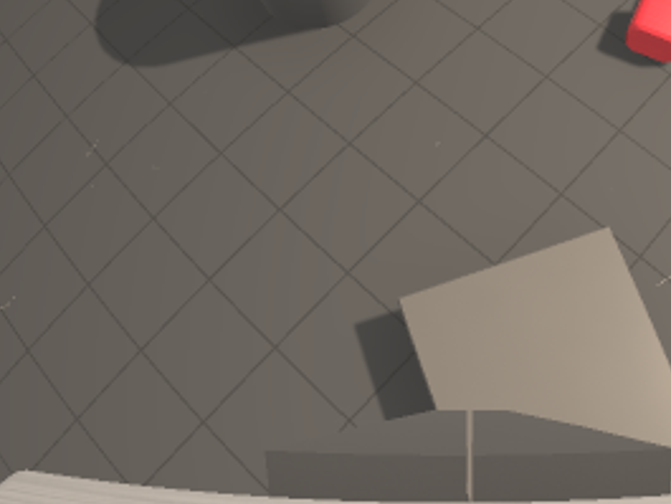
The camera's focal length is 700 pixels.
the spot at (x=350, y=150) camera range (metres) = 0.33
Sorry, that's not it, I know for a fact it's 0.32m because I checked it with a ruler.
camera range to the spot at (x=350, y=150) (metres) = 0.32
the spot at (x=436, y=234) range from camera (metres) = 0.3
